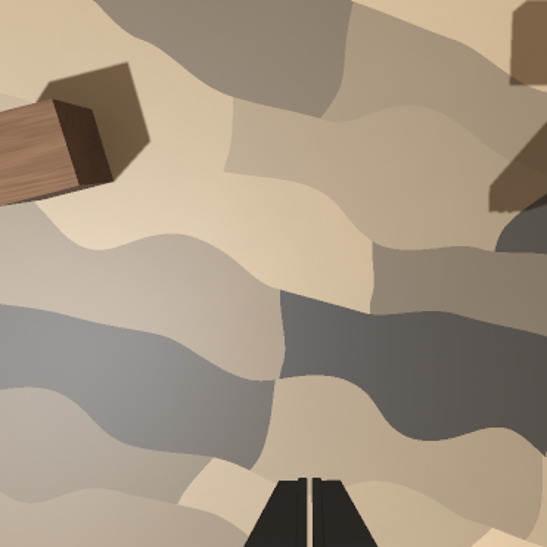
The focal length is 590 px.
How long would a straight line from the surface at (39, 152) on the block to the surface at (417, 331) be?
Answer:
14.9 centimeters
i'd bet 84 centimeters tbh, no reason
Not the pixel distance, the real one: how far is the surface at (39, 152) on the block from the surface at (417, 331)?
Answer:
14.9 centimeters
